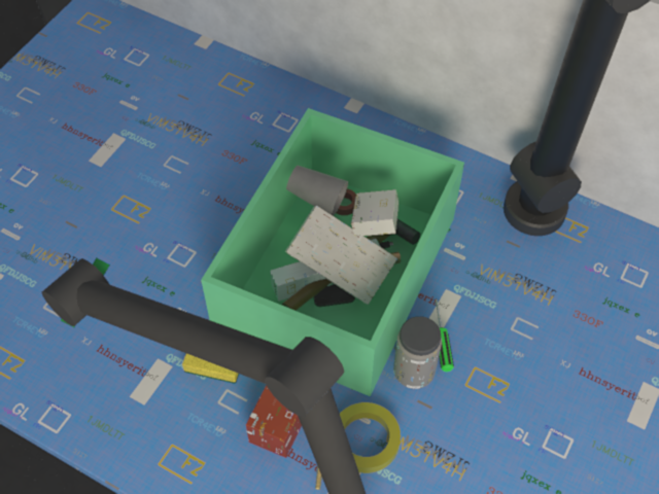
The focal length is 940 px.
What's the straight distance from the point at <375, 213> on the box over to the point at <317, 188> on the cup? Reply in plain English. 0.3 ft or so.
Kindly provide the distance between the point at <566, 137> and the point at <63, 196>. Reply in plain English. Estimated: 3.1 ft.
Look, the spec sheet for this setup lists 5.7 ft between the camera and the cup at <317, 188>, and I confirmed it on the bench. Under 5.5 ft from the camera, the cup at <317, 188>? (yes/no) No
